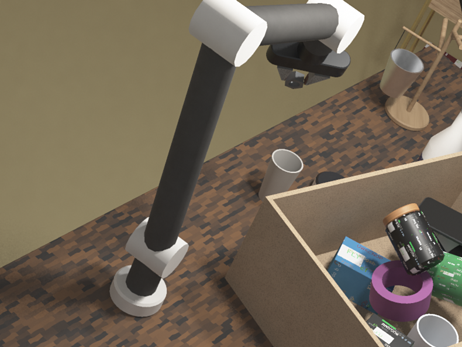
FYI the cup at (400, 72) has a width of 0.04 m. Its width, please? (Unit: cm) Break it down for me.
True span = 4.0 cm (from the question)
Answer: 4.0 cm
